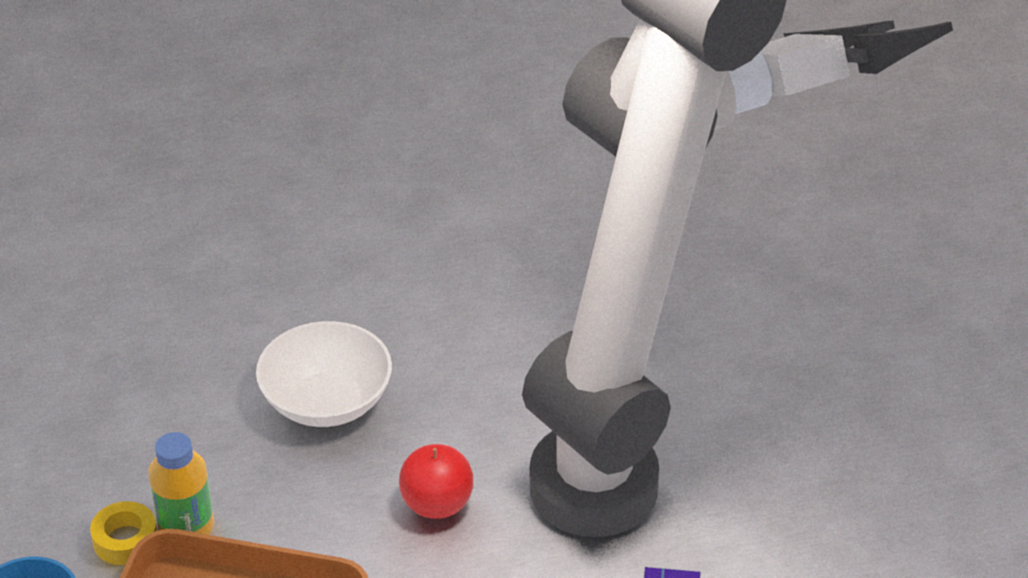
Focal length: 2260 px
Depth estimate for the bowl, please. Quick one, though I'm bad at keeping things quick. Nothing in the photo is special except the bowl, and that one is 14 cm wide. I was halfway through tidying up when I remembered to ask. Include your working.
Actual span ~ 14.0 cm (your figure)
Endpoints: (256, 374), (389, 374)
Span in pixels = 389 - 256 = 133 px
Depth = focal length * actual span / span in pixels = 2260 * 14.0 / 133 = 237.9 cm
